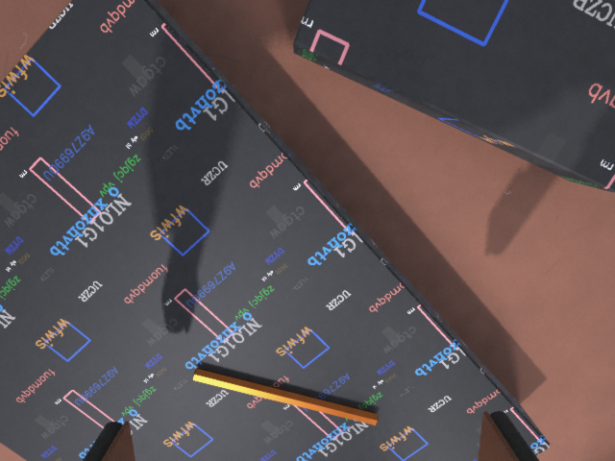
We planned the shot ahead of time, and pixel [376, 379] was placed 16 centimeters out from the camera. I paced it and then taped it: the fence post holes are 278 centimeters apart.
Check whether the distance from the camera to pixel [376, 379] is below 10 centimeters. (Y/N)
N.
